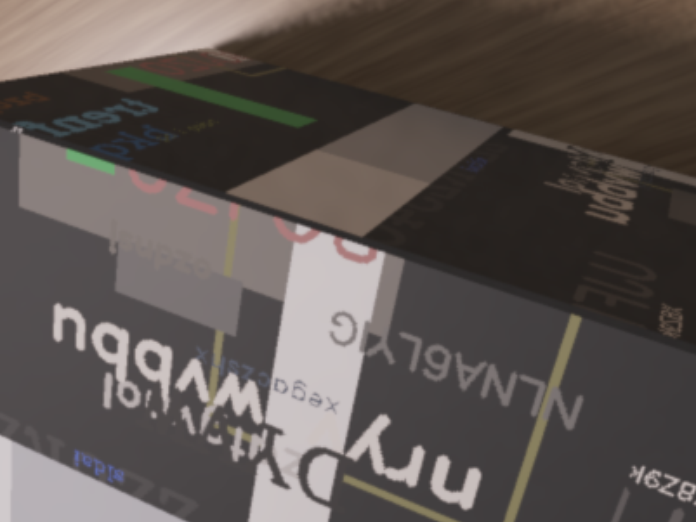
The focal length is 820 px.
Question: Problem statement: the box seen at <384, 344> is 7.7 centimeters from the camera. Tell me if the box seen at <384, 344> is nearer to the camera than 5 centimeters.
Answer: No.

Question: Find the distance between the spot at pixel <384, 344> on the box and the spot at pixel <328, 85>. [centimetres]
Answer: I get 6.5 centimeters.

